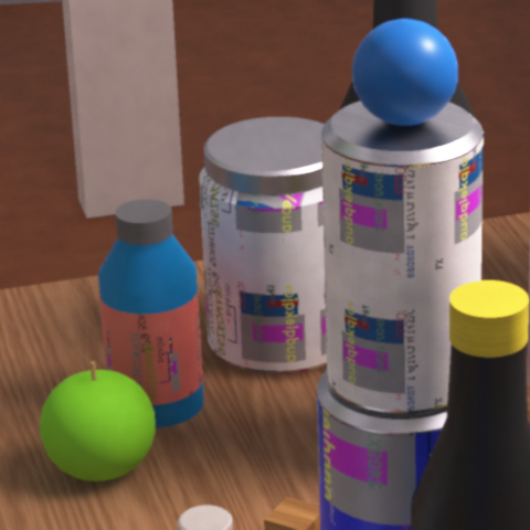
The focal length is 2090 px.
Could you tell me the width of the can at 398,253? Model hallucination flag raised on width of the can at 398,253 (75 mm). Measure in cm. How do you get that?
Distance from the camera ≈ 86.3 cm
Edges: (325, 258), (480, 258)
Apparent span = 480 - 325 = 155 px
Real span = distance from the camera * apparent span / focal length = 86.3 * 155 / 2090 = 6.4 cm
